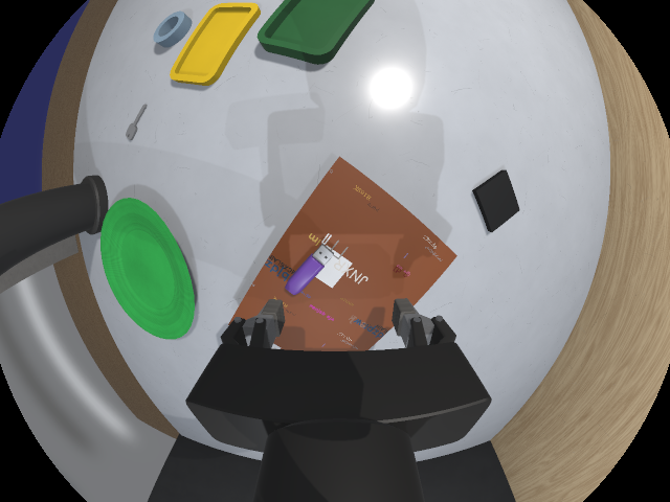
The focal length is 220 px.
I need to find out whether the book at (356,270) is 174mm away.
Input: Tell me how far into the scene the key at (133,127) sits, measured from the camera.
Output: 156mm.
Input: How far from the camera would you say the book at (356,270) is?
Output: 178mm.
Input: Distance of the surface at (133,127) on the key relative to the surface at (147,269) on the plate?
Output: 184mm.
